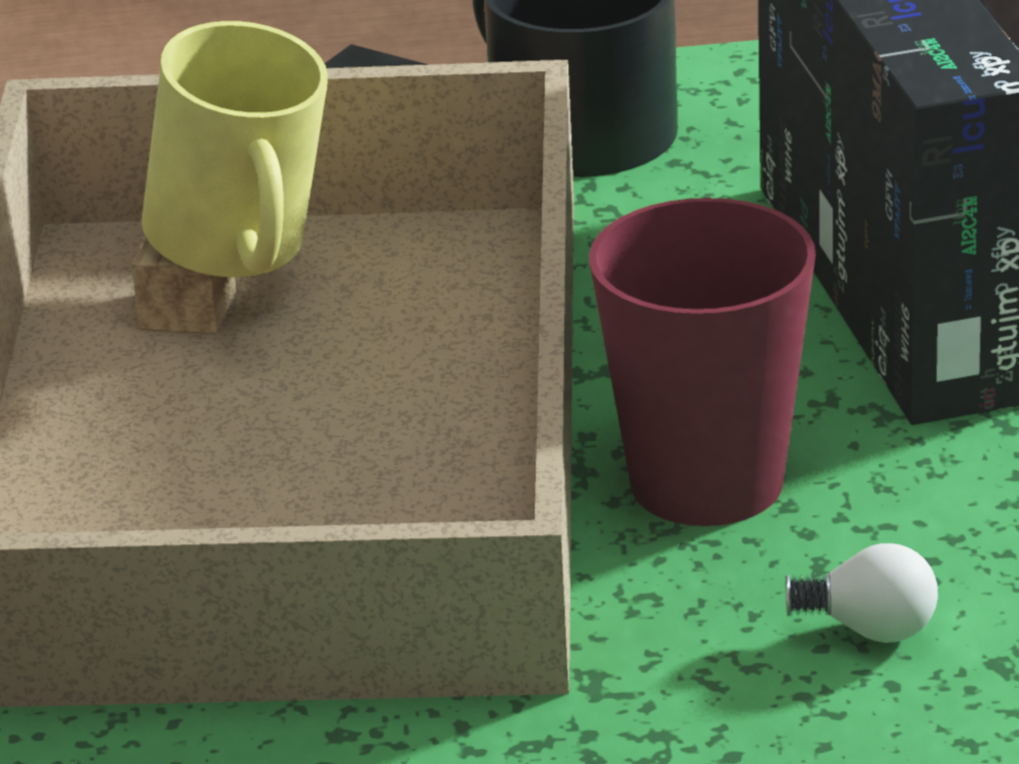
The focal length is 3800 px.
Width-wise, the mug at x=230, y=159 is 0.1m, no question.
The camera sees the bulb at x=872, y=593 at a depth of 2.04m.
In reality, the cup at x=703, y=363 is 0.11m wide.
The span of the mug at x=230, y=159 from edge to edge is 0.1m.
